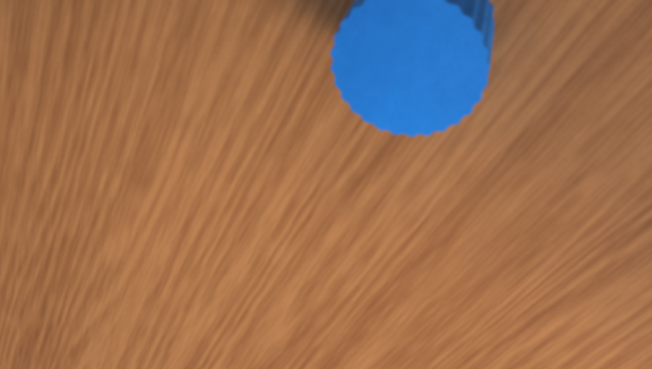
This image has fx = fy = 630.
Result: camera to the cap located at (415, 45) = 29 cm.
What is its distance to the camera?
29 cm
